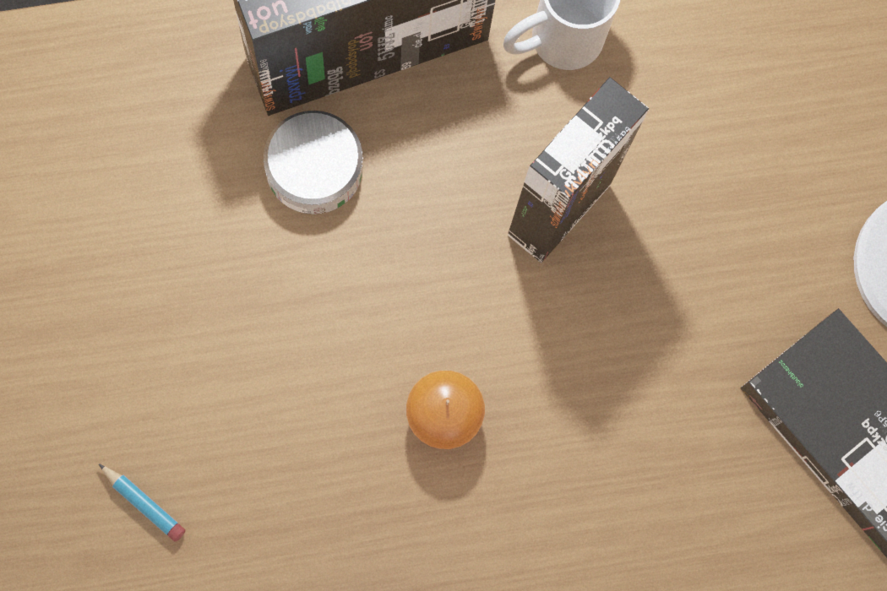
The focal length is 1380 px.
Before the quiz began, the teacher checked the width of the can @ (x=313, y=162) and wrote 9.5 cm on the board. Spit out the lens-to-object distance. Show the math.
Actual size ≈ 9.5 cm (as stated)
Edge pixels: (263, 162), (361, 162)
Size in the image = 361 - 263 = 98 px
Depth = focal length * actual size / size in the image = 1380 * 9.5 / 98 = 133.8 cm
